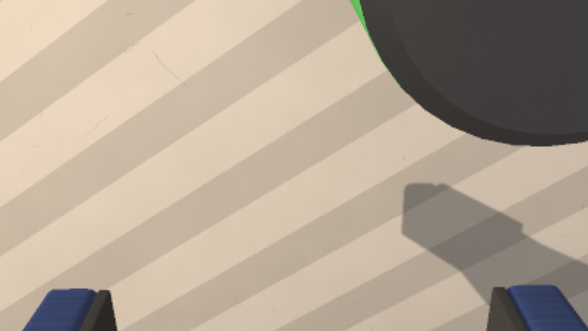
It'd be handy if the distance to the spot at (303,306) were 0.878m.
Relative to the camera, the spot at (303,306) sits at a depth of 0.267m.
